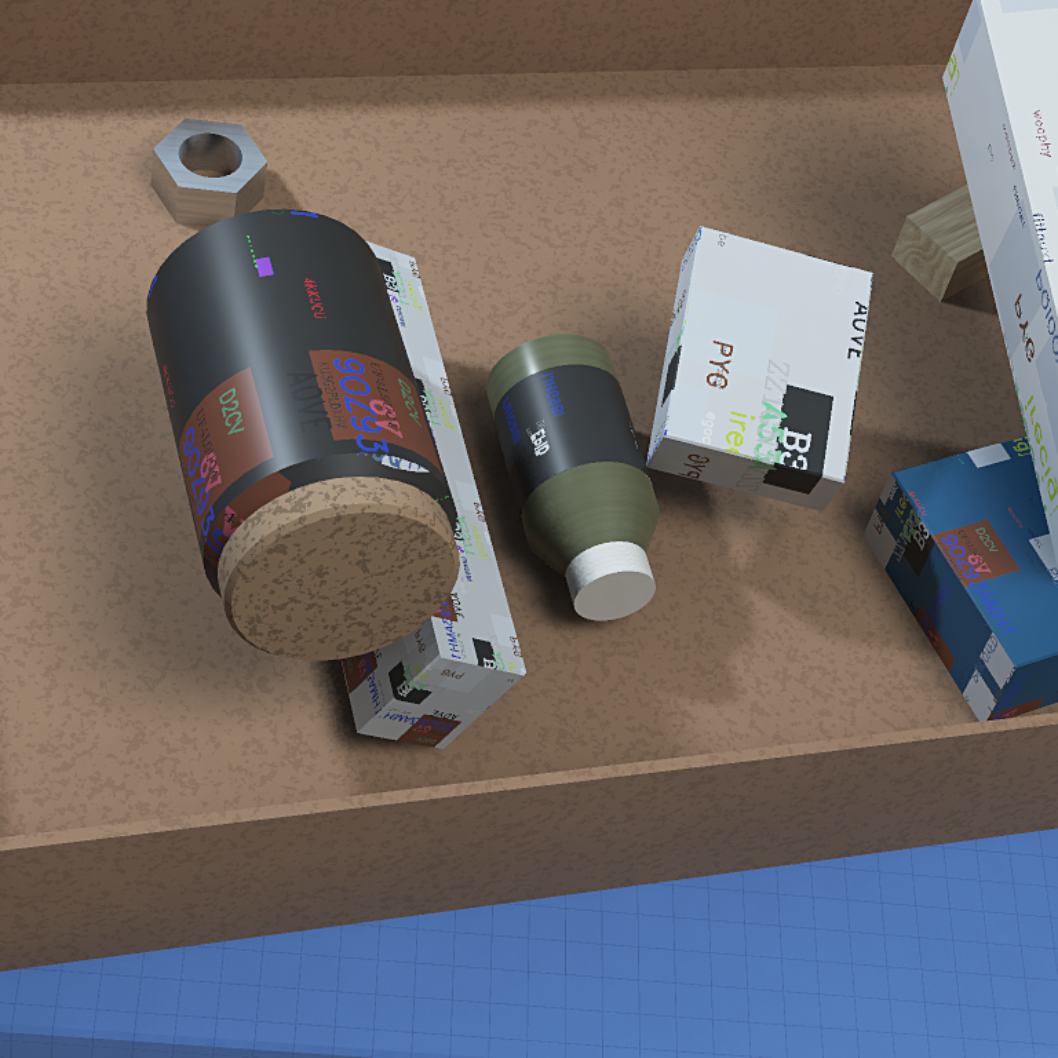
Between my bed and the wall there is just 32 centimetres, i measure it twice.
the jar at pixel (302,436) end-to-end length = 15 centimetres.
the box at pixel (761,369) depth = 90 centimetres.
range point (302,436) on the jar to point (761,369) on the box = 20 centimetres.
